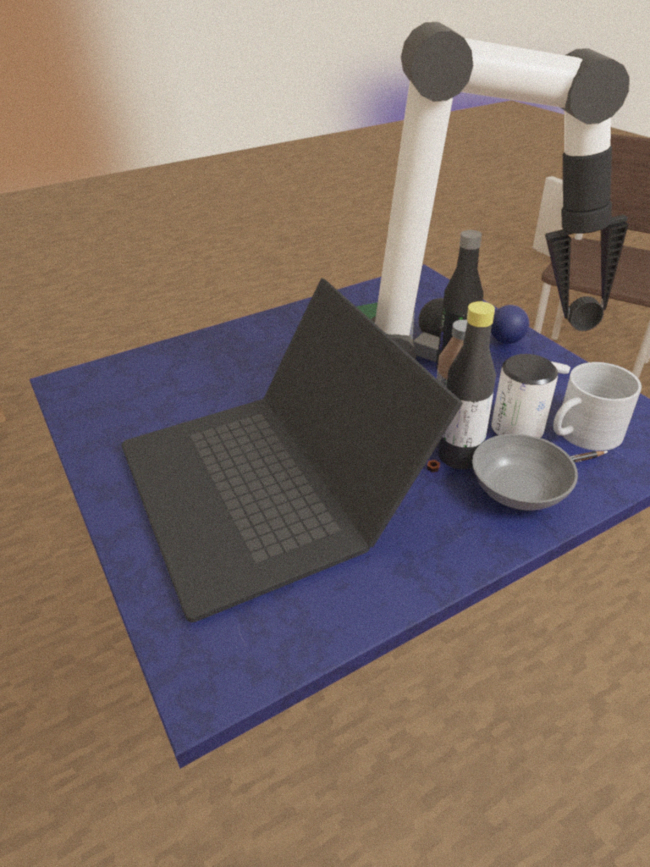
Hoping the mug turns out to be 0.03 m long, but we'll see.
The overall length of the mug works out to 0.13 m.
